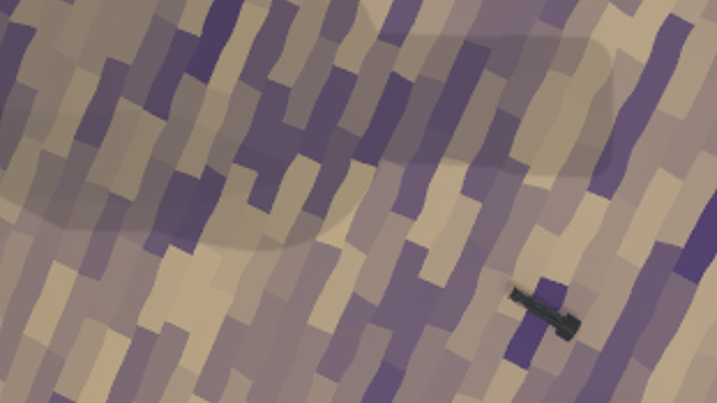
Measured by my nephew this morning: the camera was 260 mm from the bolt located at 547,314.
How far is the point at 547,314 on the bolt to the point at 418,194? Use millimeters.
55 mm
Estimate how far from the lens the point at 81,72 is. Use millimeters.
295 mm
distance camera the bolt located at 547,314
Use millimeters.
260 mm
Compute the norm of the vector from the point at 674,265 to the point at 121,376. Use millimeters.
182 mm
